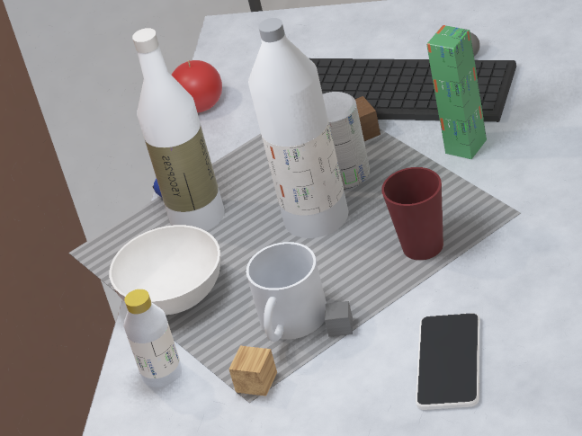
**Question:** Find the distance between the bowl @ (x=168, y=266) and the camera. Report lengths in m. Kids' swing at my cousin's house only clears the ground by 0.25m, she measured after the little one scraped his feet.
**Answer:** 2.3

